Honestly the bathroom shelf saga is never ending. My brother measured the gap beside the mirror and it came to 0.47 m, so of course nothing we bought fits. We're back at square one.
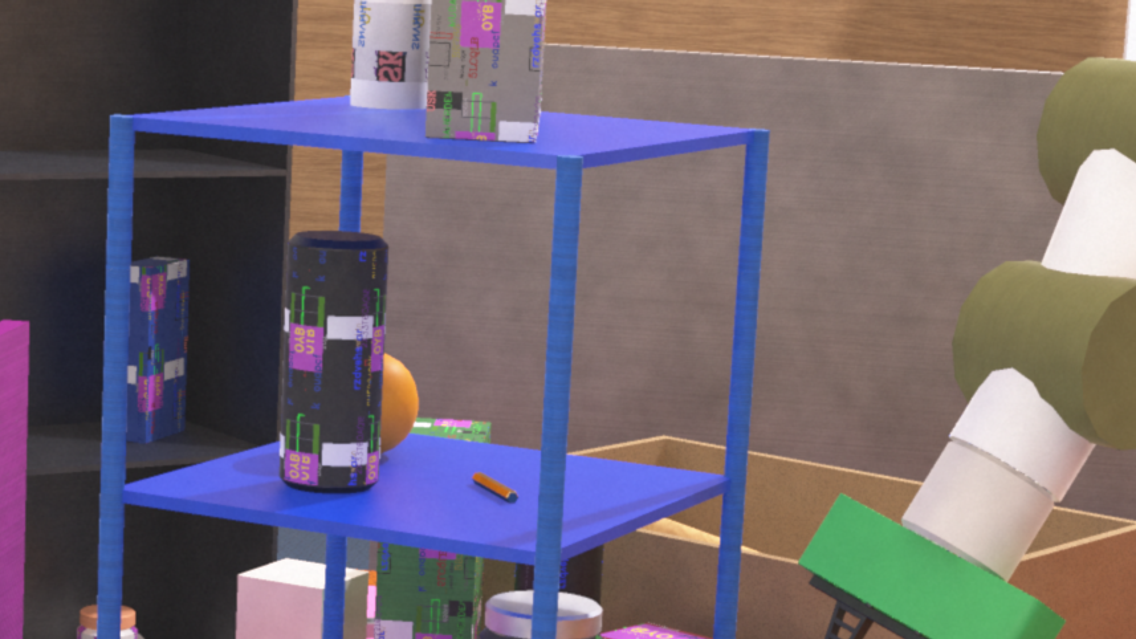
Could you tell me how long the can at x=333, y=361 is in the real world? approx. 0.14 m
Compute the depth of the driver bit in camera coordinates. approx. 1.66 m
